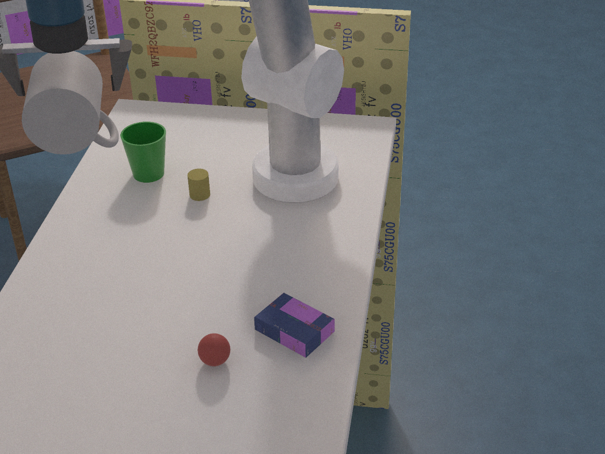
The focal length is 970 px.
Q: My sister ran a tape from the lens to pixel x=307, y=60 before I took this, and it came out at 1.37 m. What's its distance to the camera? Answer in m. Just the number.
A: 1.37
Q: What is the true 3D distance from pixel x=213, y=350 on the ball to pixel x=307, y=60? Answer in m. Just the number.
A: 0.44
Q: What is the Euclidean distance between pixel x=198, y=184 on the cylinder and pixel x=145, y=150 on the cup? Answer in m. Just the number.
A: 0.1
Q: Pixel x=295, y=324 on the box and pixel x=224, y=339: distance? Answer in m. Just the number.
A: 0.1
